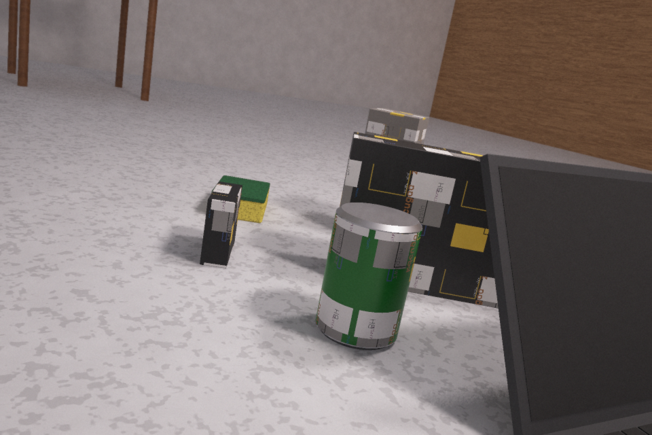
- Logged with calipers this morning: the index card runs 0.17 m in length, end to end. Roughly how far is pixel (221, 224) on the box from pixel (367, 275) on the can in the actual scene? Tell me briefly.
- Pixel (221, 224) on the box and pixel (367, 275) on the can are 0.194 m apart.
